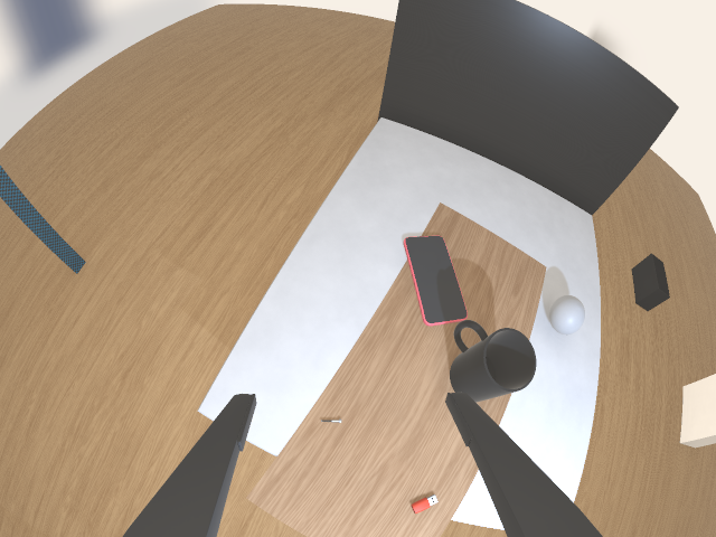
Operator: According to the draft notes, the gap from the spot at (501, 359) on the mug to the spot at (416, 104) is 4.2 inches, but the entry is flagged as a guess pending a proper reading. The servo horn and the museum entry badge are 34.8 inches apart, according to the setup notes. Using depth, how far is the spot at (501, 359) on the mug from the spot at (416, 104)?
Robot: around 22.3 inches
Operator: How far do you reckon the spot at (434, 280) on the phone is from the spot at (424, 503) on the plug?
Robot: around 12.8 inches
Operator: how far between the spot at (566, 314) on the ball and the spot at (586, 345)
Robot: around 4.7 inches
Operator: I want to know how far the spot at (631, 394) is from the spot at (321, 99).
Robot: around 111 inches
